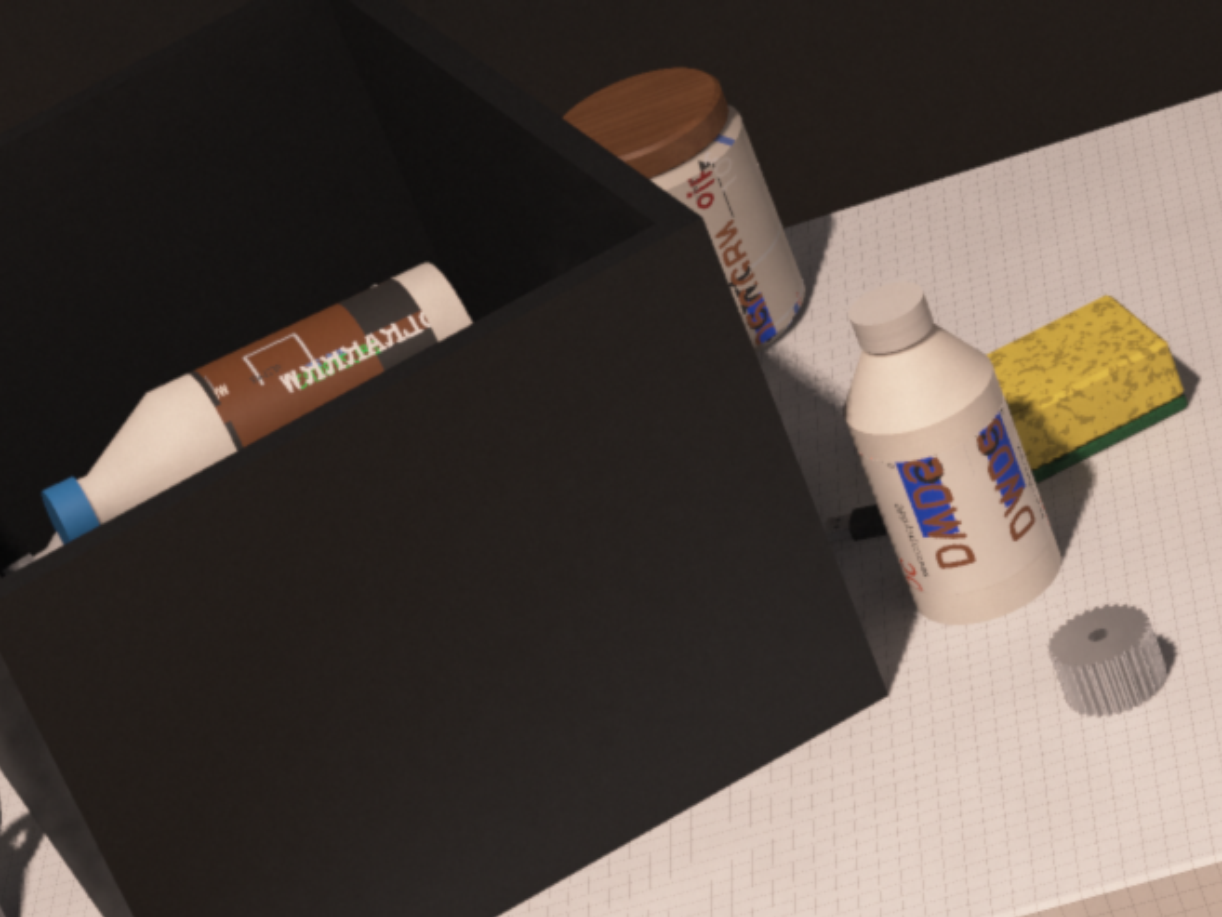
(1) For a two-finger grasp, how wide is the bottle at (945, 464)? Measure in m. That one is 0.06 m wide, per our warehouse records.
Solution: 0.06 m
